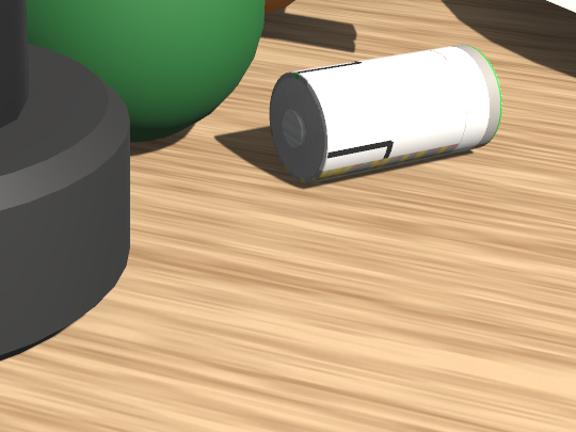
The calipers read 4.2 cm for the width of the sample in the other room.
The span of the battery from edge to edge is 2.5 cm.
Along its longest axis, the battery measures 5.5 cm.
